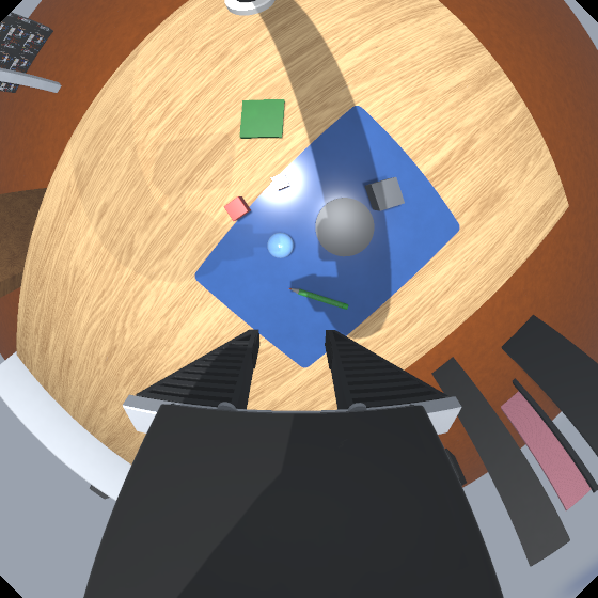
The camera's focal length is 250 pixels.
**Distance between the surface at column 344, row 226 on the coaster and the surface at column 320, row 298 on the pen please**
Approximately 4.9 inches.

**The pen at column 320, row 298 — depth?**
The depth is 16.8 inches.

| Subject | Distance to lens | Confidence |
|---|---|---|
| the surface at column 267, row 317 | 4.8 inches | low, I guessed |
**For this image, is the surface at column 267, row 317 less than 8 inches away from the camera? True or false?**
false

